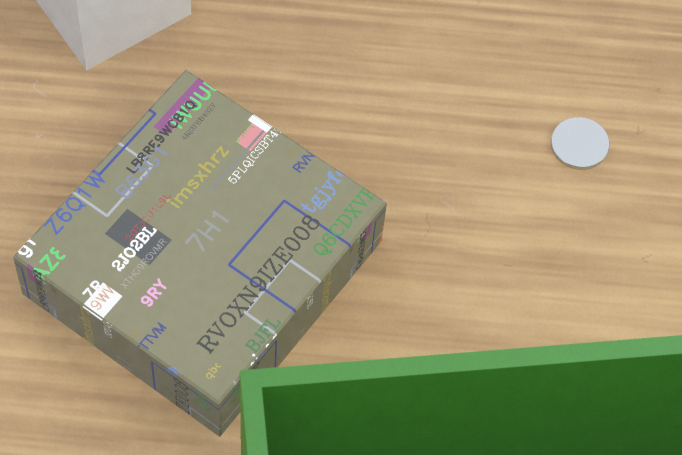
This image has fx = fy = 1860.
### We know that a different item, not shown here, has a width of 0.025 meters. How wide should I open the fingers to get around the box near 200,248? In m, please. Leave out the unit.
0.082

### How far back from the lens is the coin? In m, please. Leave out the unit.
0.605

